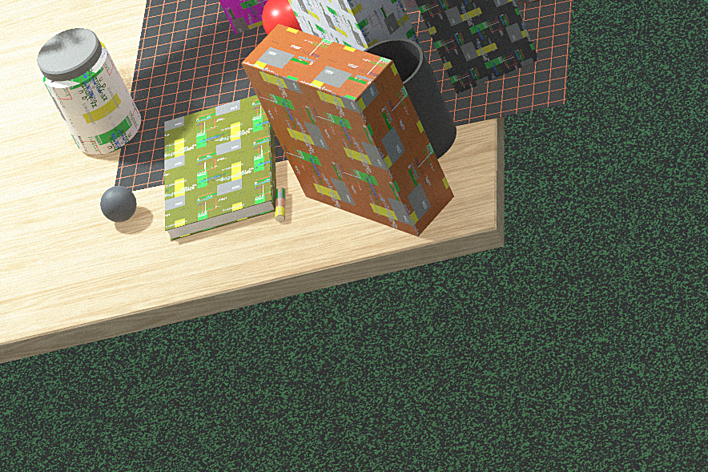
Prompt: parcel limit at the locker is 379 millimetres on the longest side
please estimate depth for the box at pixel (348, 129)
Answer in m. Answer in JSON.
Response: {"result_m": 4.51}

